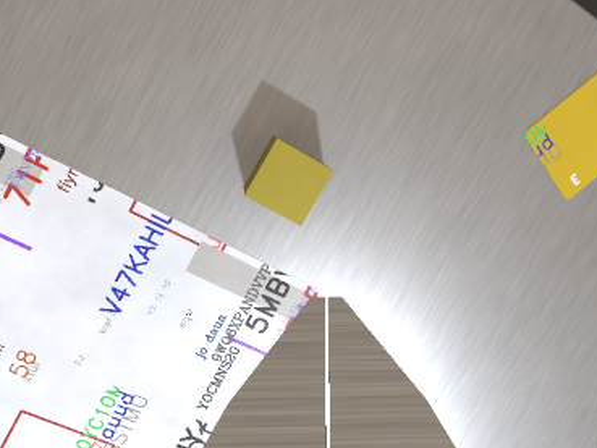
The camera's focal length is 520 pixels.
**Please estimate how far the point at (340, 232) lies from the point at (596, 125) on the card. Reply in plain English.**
Just about 0.173 m.

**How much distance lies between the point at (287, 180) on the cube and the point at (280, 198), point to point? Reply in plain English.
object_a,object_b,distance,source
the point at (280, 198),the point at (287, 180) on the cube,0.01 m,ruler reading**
I get 0.01 m.

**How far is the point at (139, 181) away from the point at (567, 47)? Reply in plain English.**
0.271 m

